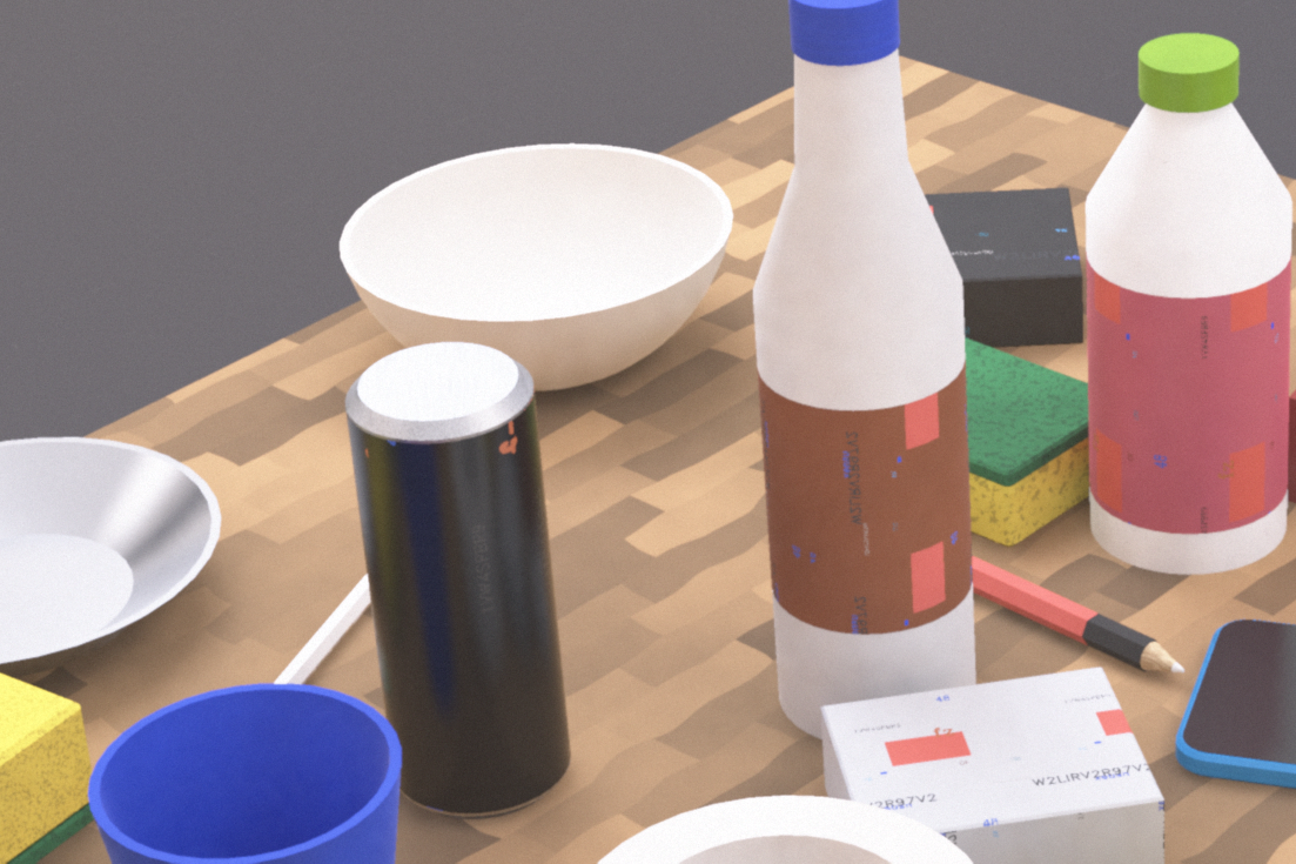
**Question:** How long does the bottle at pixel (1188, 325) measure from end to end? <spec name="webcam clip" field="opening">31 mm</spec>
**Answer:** 173 mm

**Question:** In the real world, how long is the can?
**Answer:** 140 mm

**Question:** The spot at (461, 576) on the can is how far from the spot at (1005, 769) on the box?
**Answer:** 161 mm

